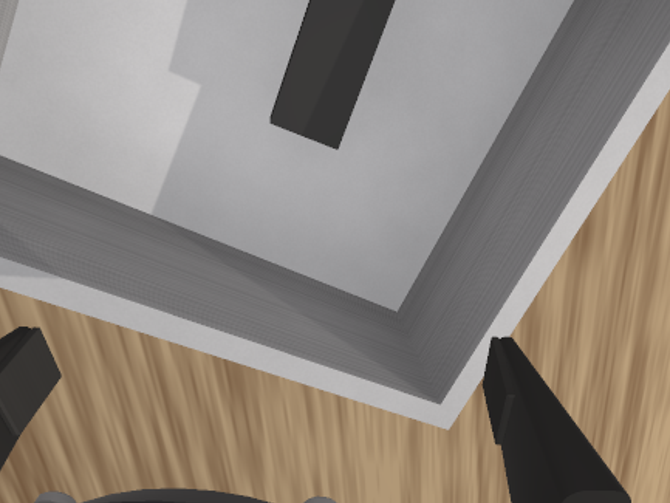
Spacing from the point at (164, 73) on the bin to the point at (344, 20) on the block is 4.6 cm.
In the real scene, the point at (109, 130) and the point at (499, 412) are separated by 11.2 cm, point to point.
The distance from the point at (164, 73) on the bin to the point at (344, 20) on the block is 4.6 cm.
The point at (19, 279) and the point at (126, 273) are 1.8 cm apart.
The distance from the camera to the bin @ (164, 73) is 12.8 cm.
